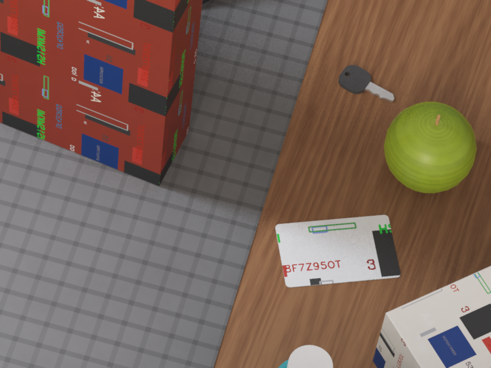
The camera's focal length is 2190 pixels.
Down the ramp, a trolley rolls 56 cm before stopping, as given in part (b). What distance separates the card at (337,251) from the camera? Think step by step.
True span ~ 8.6 cm
Endpoints: (280, 256), (394, 245)
Span in pixels = sqrt((394 - 280)**2 + (256 - 245)**2) = 115 px
Depth = focal length * true span / span in pixels = 2190 * 8.6 / 115 = 163.8 cm
